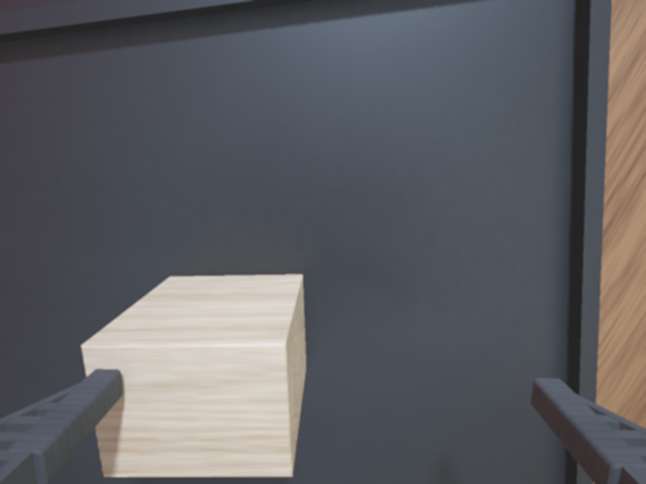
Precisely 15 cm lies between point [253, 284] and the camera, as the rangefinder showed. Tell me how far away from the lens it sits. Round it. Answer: 15 cm
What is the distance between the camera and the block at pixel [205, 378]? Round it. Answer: Roughly 11 cm
